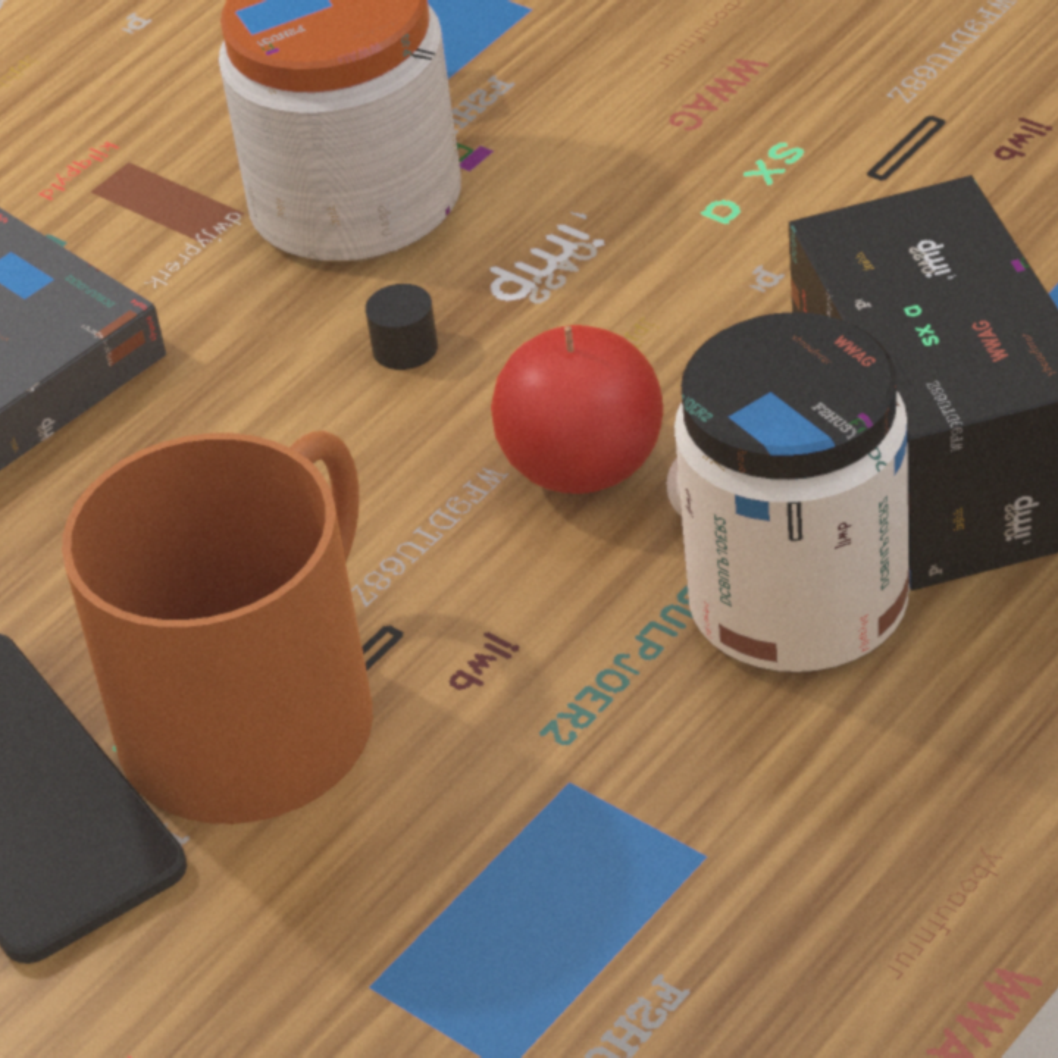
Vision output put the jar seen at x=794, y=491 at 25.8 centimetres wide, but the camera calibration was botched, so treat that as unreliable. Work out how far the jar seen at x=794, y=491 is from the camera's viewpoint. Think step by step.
True span ≈ 7.4 cm
Opposite edges: (681, 494), (907, 488)
Span in the image = √((907 − 681)² + (494 − 488)²) = 226 px
Focal length ≈ 3060 px
Depth = focal length × true span / span in the image = 3060 × 7.4 / 226 = 100.2 cm
